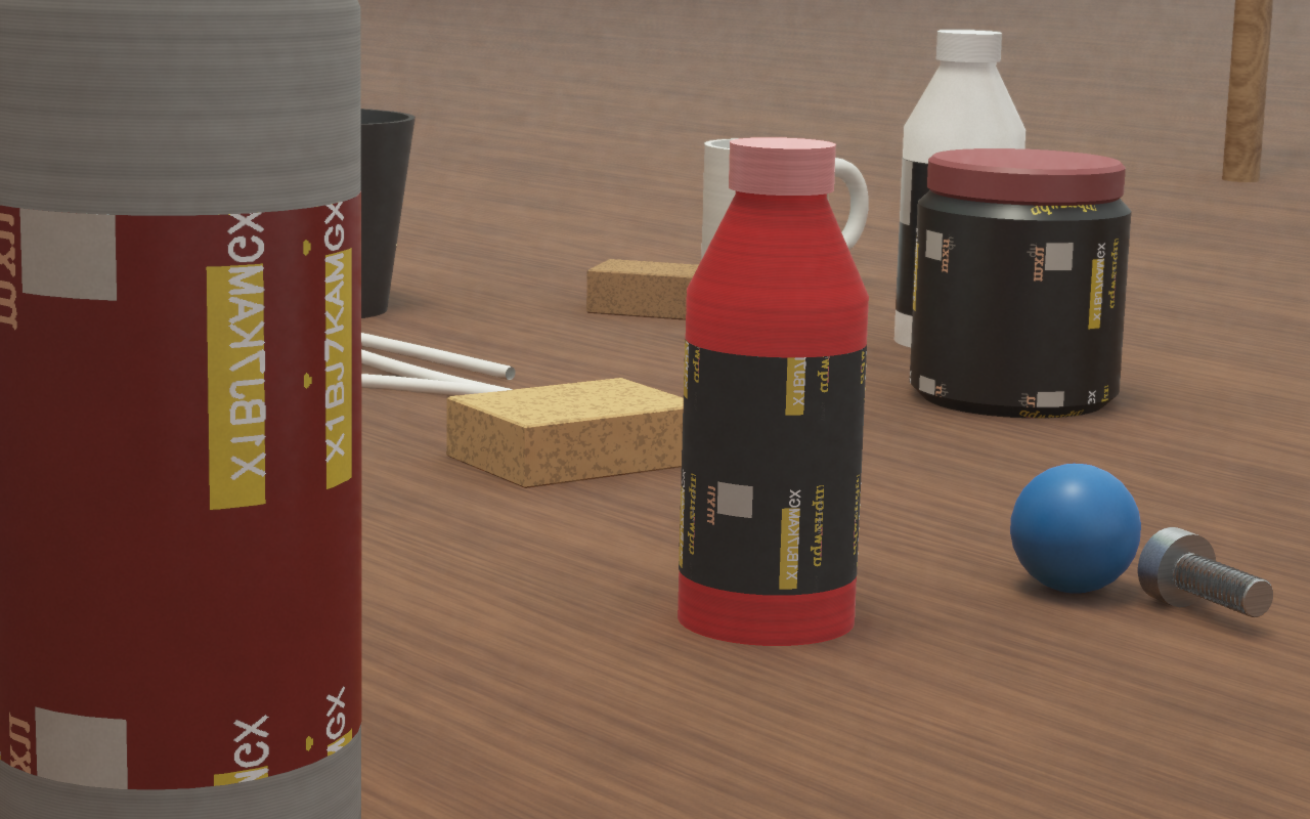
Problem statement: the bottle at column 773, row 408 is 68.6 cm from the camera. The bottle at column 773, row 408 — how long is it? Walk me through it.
Depth = 68.6 cm, as given
Edges: (764, 645), (783, 138)
Span in the image = √((783 − 764)² + (645 − 138)²) = 507 px
Focal length ≈ 2440 px
Real span = depth × span in the image ÷ focal length = 68.6 × 507 ÷ 2440 = 14.3 cm
